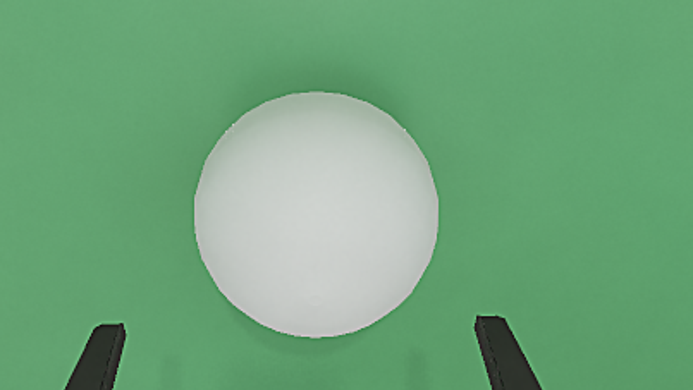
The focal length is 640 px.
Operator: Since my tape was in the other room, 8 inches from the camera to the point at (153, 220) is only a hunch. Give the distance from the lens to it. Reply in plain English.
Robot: Approximately 9 inches.
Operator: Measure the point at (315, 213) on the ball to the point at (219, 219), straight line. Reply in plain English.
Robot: approx 1 inch
